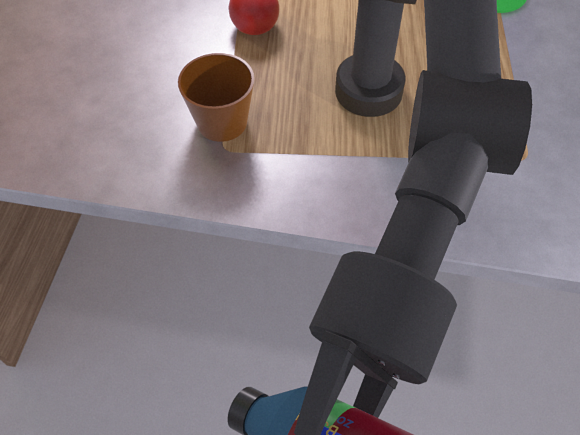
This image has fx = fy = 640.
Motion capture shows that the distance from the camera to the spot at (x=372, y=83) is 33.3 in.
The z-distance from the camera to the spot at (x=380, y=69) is 32.5 in.
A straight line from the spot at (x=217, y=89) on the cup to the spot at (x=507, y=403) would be 40.6 in long.
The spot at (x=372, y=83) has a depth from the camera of 33.3 in.
